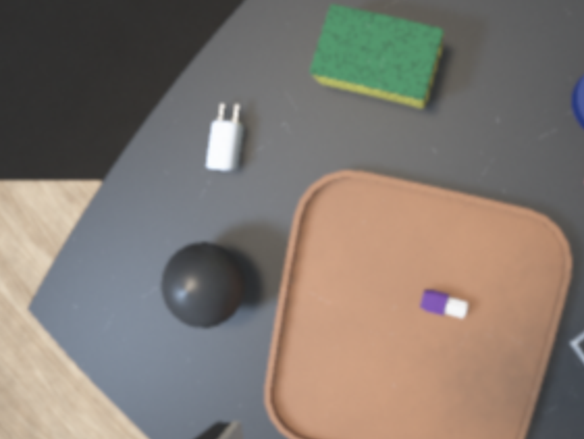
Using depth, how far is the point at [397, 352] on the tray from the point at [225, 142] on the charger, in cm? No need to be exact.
roughly 21 cm

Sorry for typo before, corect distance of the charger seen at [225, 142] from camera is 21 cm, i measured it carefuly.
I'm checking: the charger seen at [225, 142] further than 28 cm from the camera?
nope

